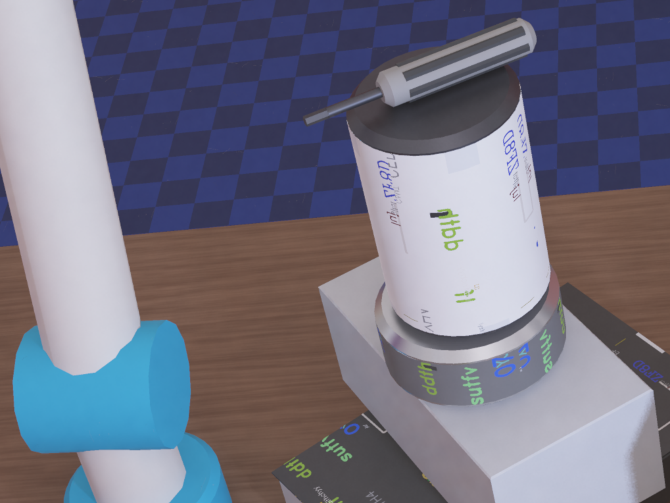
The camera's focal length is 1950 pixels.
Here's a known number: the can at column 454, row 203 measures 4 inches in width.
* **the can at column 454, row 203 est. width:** 4 inches
